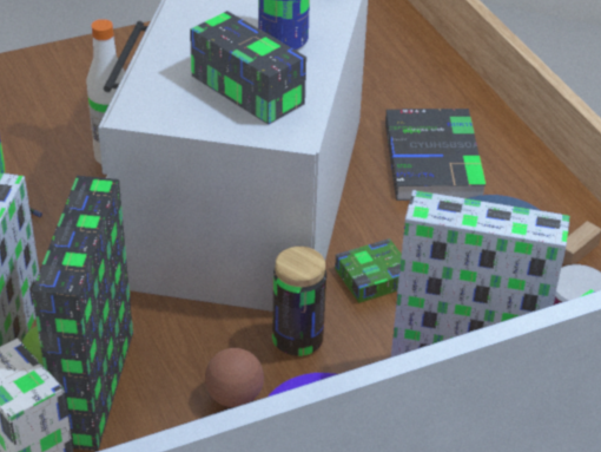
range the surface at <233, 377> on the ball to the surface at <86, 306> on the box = 23 cm
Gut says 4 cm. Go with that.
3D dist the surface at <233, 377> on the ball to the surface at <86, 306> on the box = 23 cm
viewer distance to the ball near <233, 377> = 155 cm
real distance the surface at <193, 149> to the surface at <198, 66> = 13 cm
